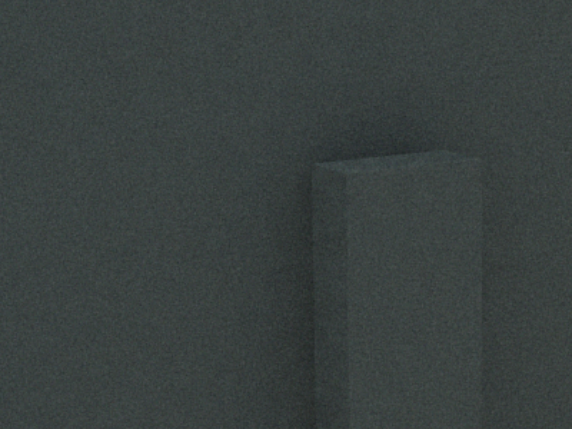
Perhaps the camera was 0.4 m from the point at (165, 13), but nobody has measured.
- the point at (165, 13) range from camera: 0.597 m
